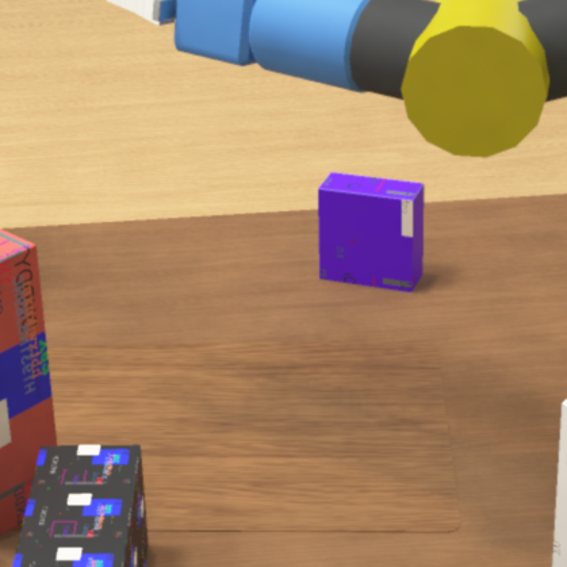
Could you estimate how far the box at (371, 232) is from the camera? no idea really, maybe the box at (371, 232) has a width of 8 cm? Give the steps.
Actual size ≈ 8.2 cm
Edge pixels: (318, 232), (422, 232)
Size in pixels = 422 - 318 = 104 px
Focal length ≈ 1650 px
Distance from the camera = focal length * actual size / size in pixels = 1650 * 8.2 / 104 = 130.1 cm
